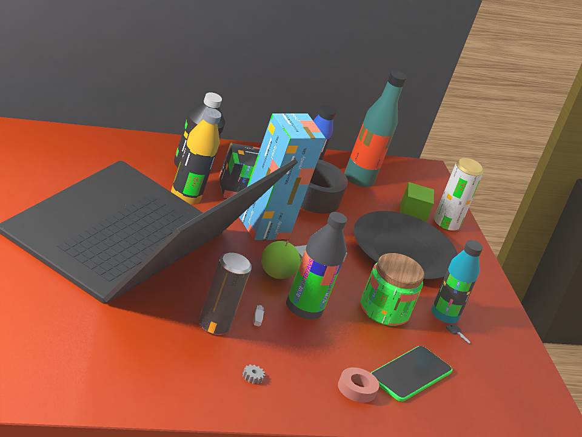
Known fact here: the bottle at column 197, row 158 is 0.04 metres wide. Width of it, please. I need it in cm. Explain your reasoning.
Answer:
Real span ≈ 4.0 cm (your figure)
Answer: 4.0 cm
